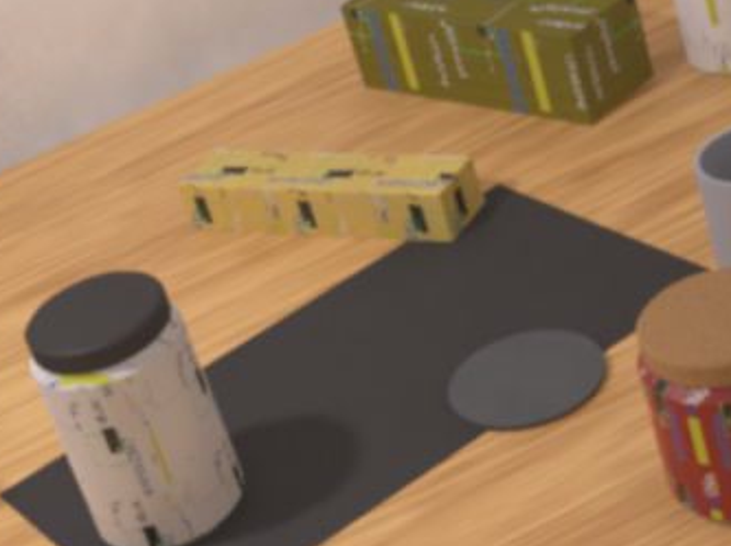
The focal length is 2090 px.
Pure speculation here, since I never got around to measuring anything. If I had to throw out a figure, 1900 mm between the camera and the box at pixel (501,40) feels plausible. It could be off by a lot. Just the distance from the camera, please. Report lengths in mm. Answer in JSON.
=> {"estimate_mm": 1372}
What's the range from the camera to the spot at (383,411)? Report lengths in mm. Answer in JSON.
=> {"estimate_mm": 1148}
